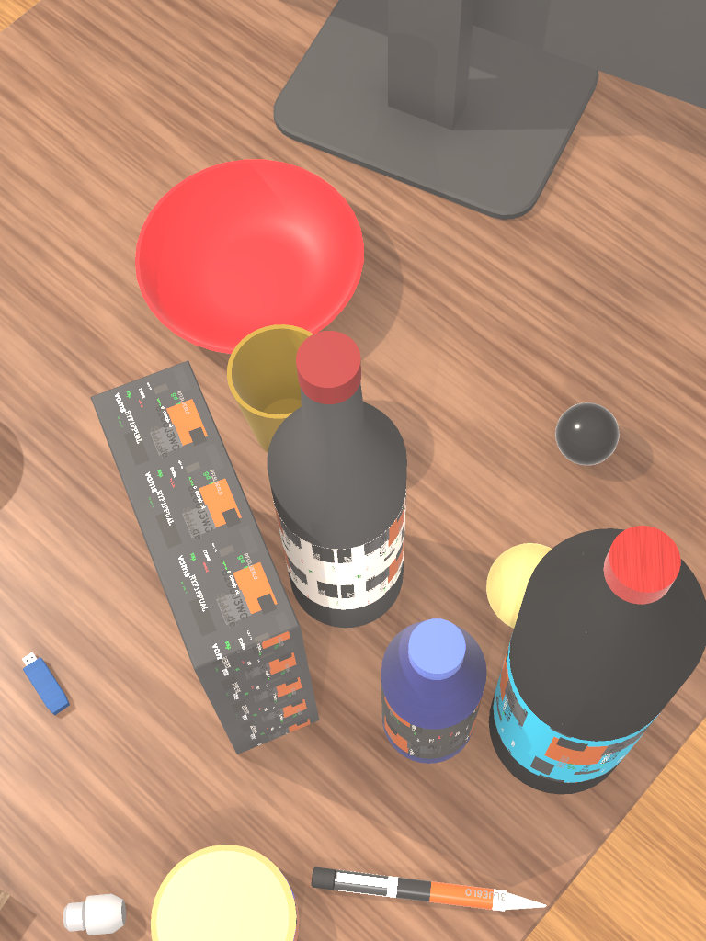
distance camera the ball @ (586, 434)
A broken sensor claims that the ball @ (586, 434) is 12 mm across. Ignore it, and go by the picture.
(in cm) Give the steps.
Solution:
Real span: about 4.2 cm
Opposite edges: (564, 456), (609, 412)
Apparent span = sqrt((609 - 564)^2 + (456 - 412)^2) = 63 px
Focal length: about 1330 px
Distance from the camera = focal length * real span / apparent span = 1330 * 4.2 / 63 = 88.7 cm
